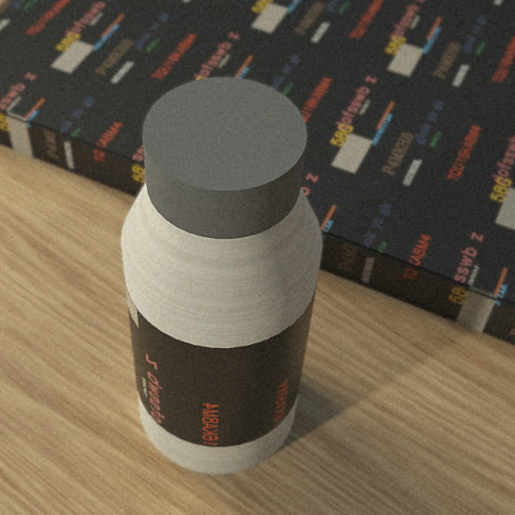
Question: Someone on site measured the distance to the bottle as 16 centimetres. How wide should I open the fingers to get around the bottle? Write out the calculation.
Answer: Distance from the camera: about 16.0 cm (given)
Opposite edges: (125, 286), (319, 264)
Span in pixels = sqrt((319 - 125)^2 + (286 - 264)^2) = 195 px
Focal length: about 880 px
Physical span = distance from the camera * span in pixels / focal length = 16.0 * 195 / 880 = 3.5 cm
